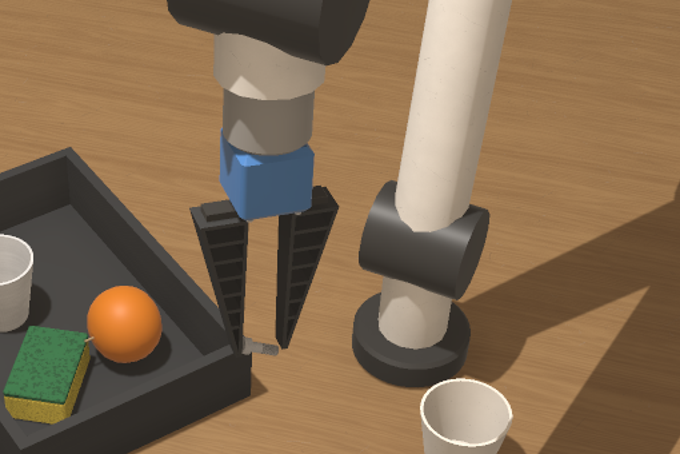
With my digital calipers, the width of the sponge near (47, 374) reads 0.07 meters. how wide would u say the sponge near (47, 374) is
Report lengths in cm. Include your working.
Physical span: about 7.0 cm (your figure)
No estimate is needed, so the answer is 7.0 cm.
